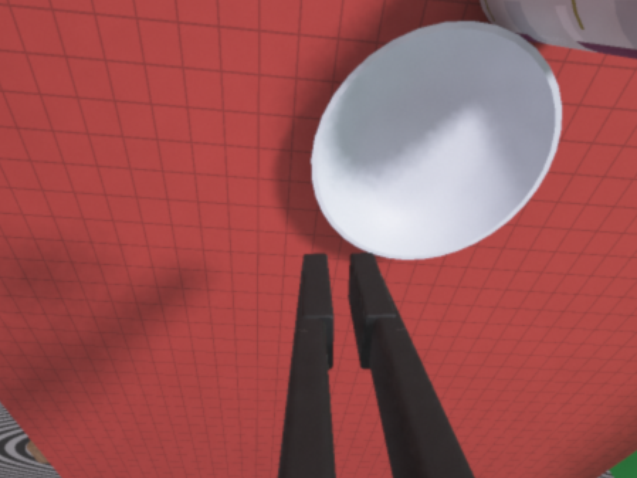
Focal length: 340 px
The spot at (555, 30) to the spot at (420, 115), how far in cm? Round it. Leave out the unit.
8
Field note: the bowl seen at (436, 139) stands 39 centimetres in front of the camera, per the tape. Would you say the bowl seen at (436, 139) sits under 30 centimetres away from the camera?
No
